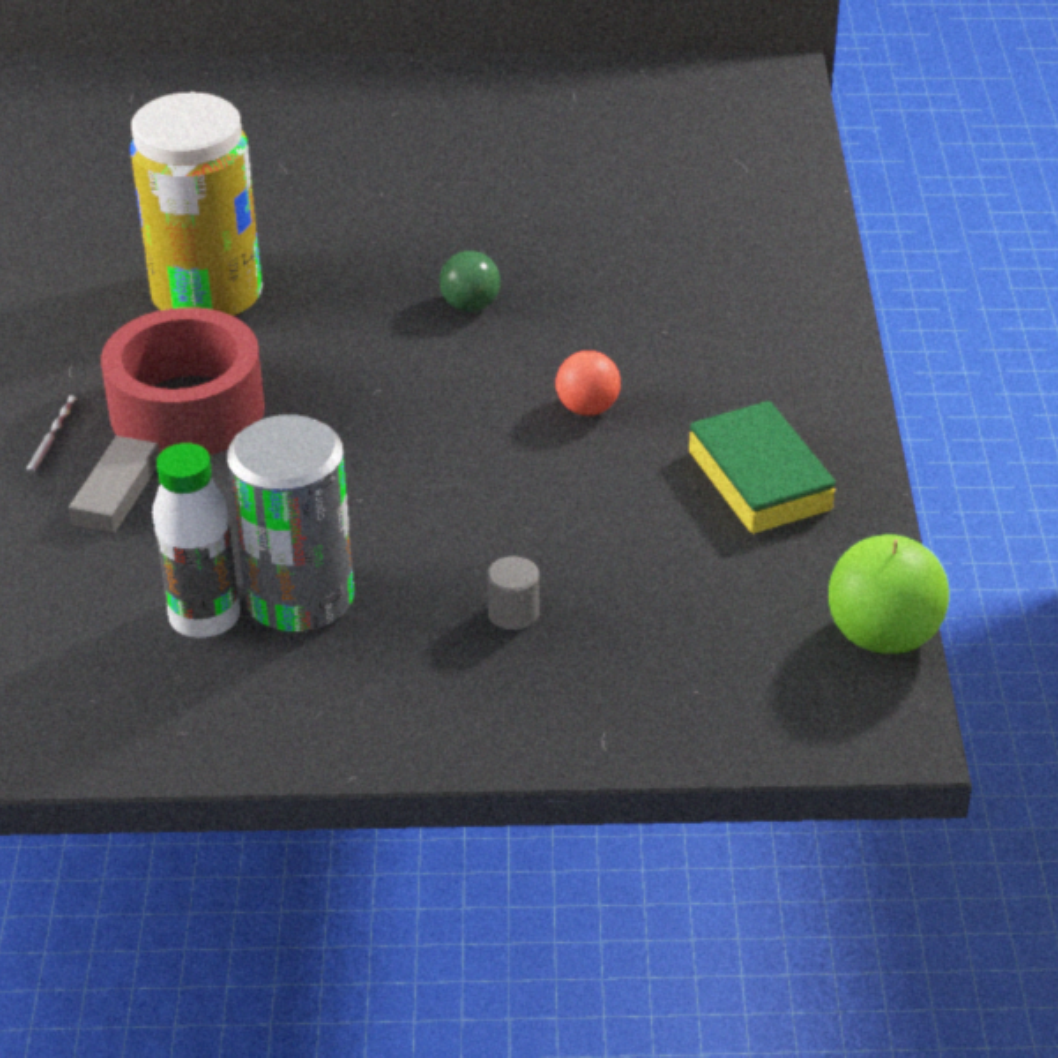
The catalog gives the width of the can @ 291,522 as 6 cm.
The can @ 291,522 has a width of 6 cm.
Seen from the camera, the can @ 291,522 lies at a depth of 125 cm.
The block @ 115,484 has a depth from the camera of 137 cm.
